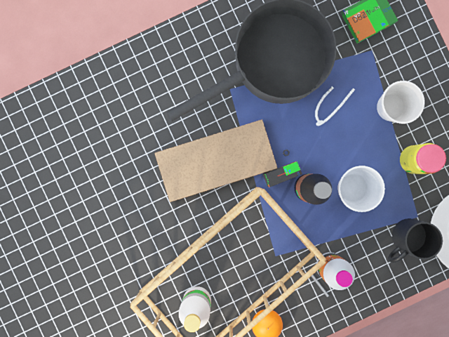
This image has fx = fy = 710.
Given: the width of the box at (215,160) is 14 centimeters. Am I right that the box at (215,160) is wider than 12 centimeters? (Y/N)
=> Y
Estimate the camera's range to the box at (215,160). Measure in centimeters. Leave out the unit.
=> 197
